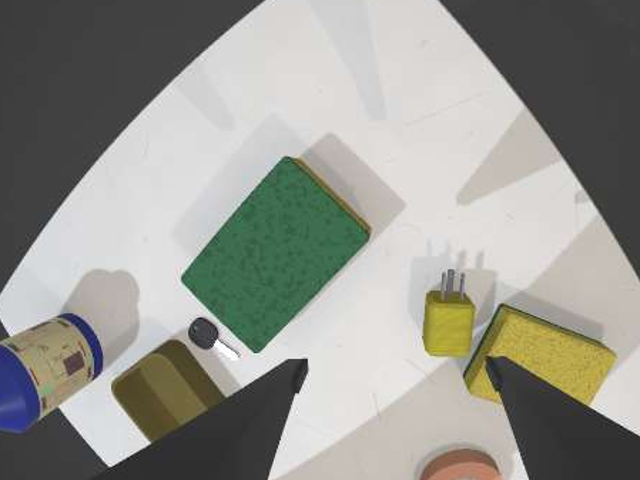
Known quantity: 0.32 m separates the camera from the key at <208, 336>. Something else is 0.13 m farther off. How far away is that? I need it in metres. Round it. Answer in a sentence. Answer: That comes to 0.45 m.
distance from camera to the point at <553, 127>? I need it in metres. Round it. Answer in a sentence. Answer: The depth of the point at <553, 127> is 1.03 m.
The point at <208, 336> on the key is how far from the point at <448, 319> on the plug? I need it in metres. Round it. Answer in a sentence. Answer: The distance from the point at <448, 319> on the plug to the point at <208, 336> on the key is 0.18 m.
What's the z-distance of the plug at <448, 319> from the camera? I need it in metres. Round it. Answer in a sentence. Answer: Measured from the camera, the plug at <448, 319> is 0.25 m away.
